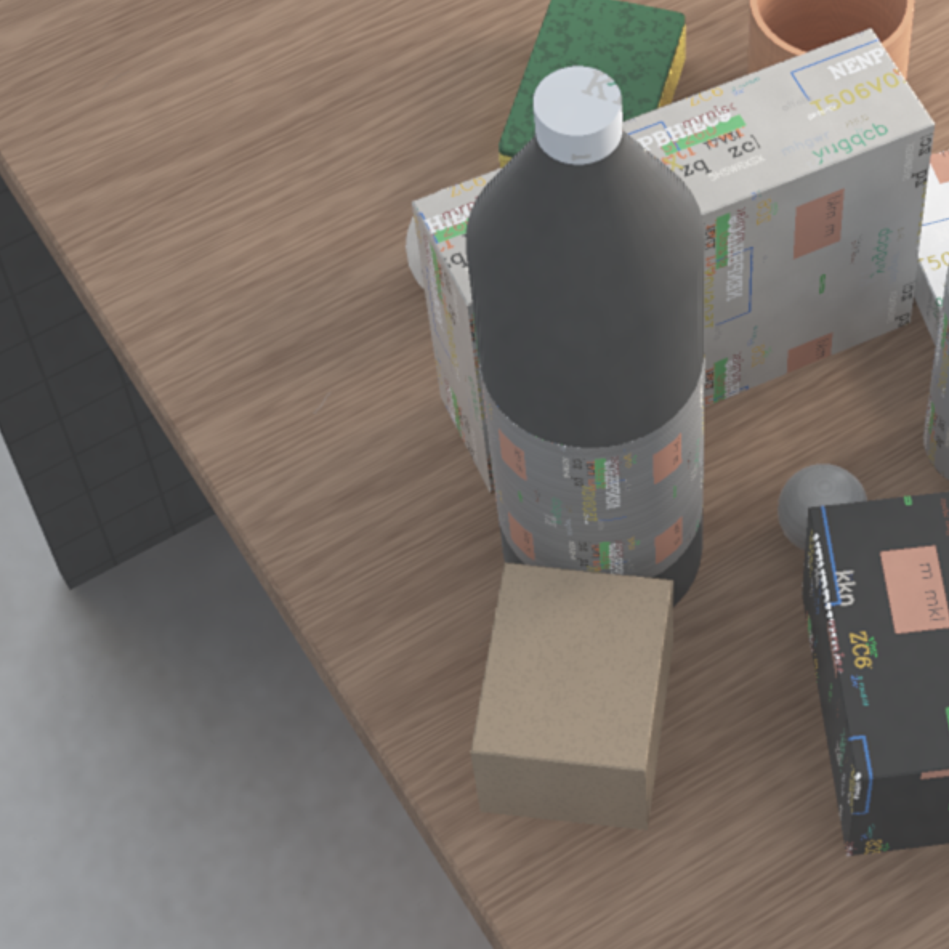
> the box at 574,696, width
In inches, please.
Edge to edge, the box at 574,696 spans 2.9 inches.
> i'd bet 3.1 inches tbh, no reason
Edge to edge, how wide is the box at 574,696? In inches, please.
The box at 574,696 has a width of 2.9 inches.
